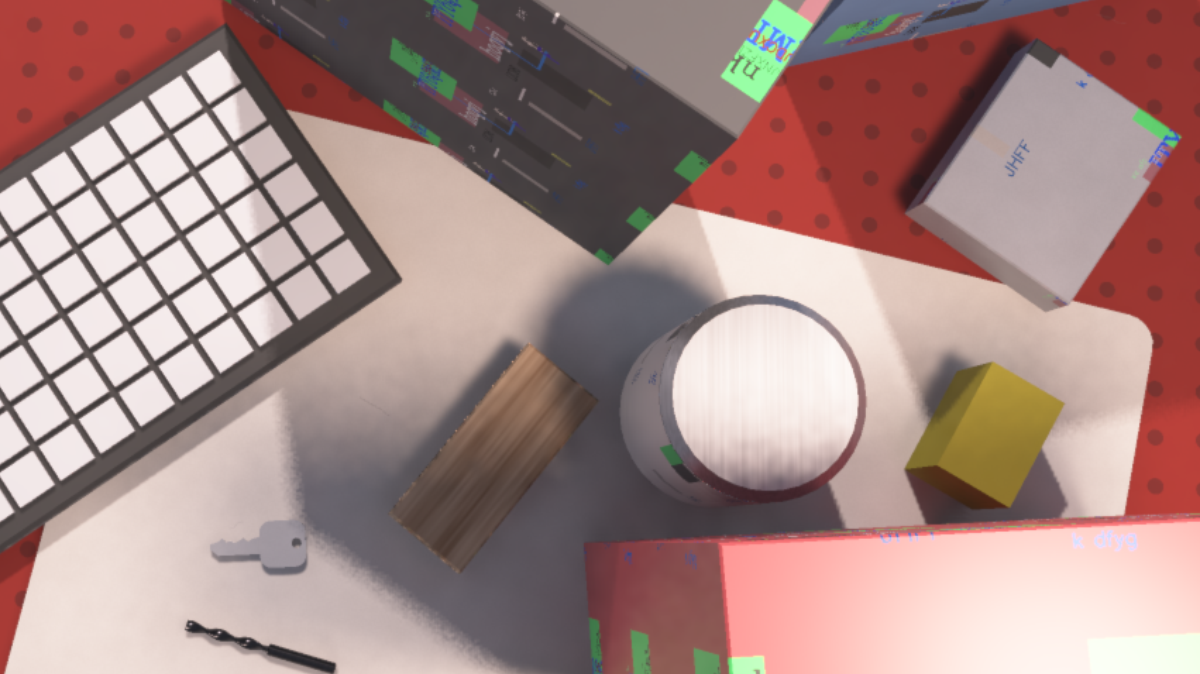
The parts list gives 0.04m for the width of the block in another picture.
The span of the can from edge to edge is 0.07m.
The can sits 0.73m from the camera.
